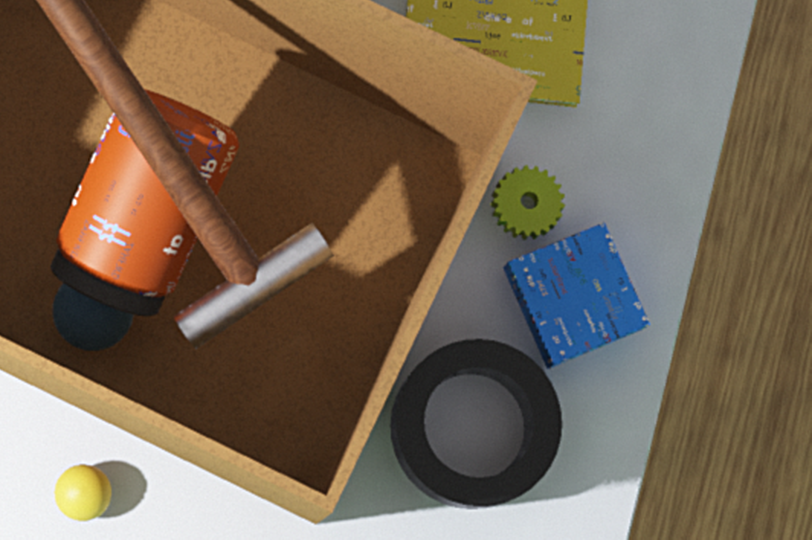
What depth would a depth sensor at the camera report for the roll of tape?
1.49m.

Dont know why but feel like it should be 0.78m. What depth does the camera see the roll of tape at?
1.49m.

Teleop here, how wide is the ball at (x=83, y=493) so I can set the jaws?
0.04m.

